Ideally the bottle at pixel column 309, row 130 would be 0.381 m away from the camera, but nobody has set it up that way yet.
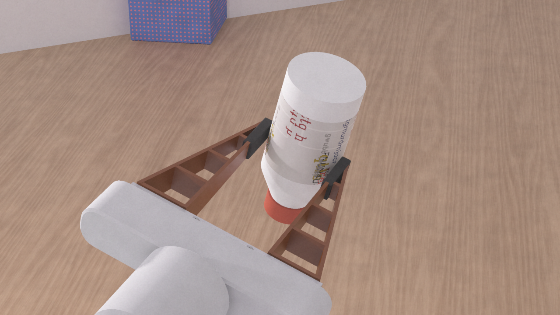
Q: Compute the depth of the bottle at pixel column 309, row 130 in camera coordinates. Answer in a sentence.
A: The bottle at pixel column 309, row 130 sits about 0.664 m away.
